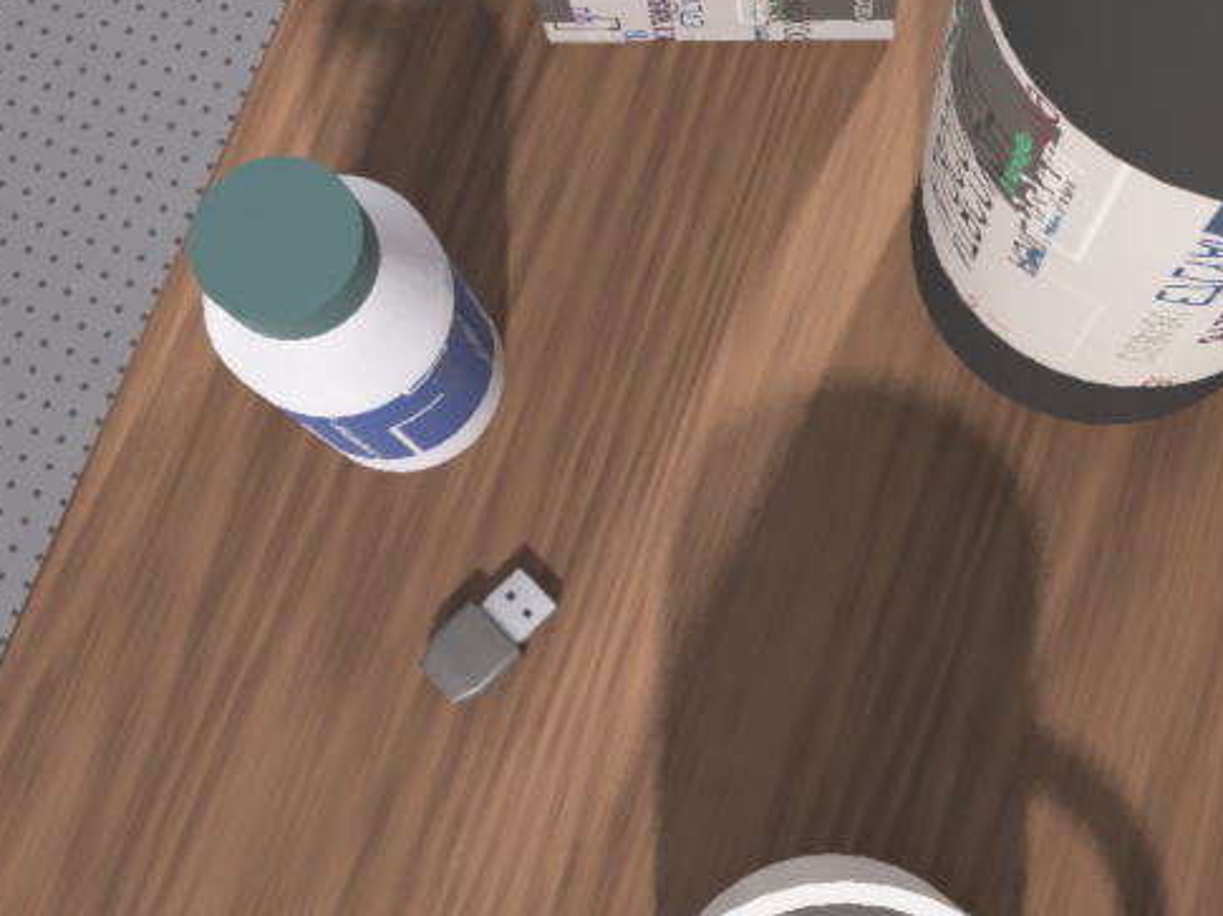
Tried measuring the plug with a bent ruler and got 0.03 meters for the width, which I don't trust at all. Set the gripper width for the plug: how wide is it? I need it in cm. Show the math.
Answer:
Depth ≈ 37.6 cm
Opposite edges: (460, 608), (516, 664)
Span in the image = √((516 - 460)² + (664 - 608)²) = 79 px
Focal length ≈ 1750 px
Actual span = depth · span in the image / focal length = 37.6 · 79 / 1750 = 1.7 cm
